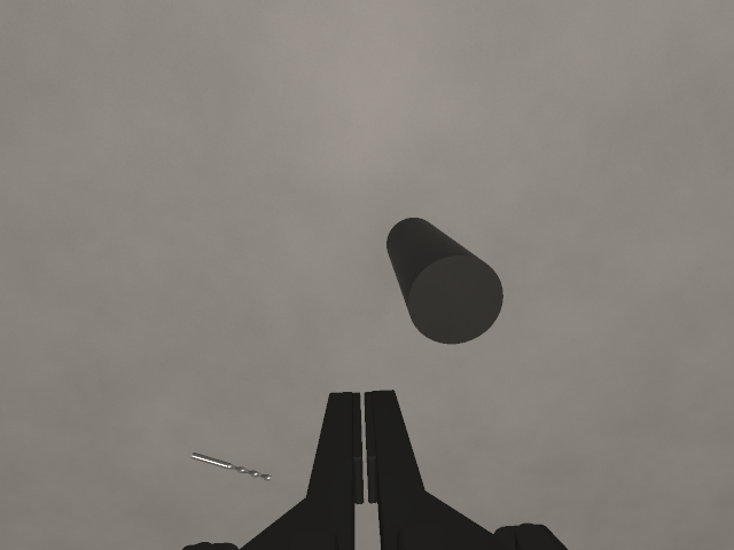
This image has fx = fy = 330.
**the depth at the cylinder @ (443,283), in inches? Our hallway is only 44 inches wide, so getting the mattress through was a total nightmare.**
3.5 inches

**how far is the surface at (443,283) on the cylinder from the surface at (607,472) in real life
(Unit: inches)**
8.6 inches

